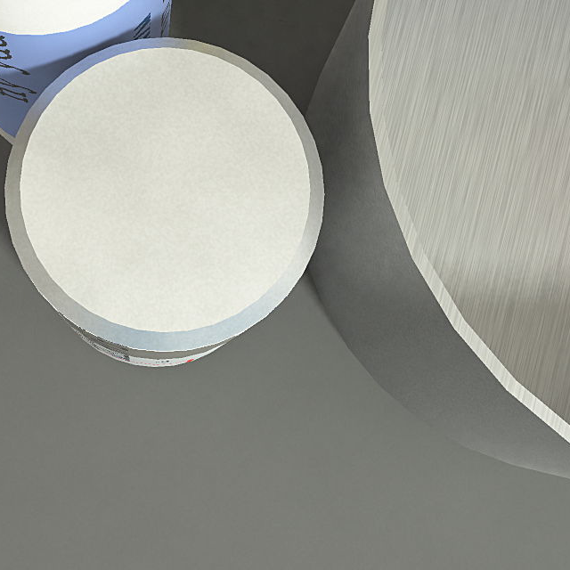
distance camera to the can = 8.5 in.
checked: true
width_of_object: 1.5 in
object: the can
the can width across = 1.5 in.
